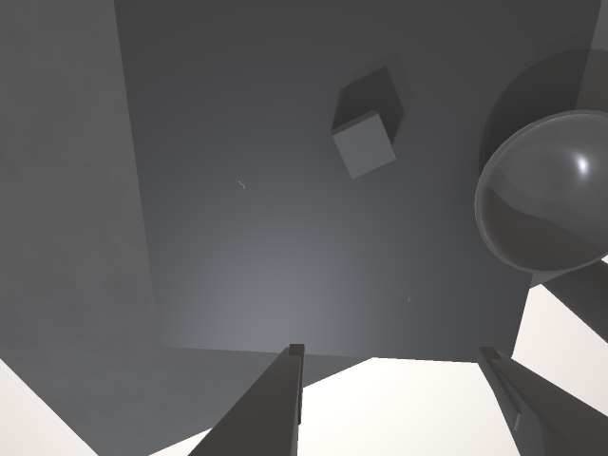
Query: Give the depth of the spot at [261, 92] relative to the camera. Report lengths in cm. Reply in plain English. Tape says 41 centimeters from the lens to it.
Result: Along the camera's viewing axis, the spot at [261, 92] is 41 centimeters out.
